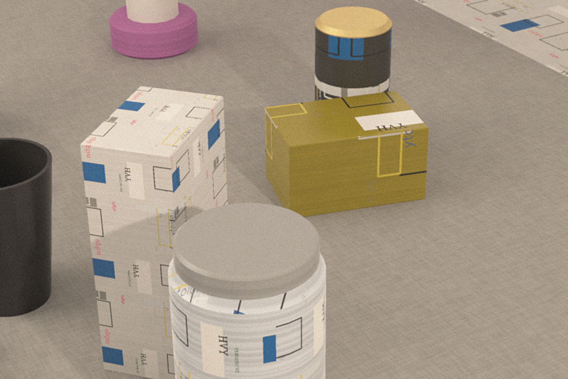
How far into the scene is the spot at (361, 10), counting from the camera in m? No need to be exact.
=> 1.02 m
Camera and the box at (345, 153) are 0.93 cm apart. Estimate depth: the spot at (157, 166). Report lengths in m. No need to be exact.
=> 0.69 m
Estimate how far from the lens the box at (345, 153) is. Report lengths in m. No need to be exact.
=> 0.93 cm can't be right. It looks like about 0.93 m.
